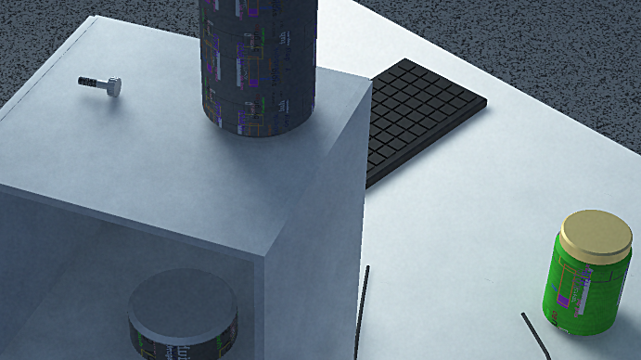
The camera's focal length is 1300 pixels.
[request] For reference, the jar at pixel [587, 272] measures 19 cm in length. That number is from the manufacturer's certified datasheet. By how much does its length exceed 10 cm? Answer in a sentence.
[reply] That comes to 9 cm.
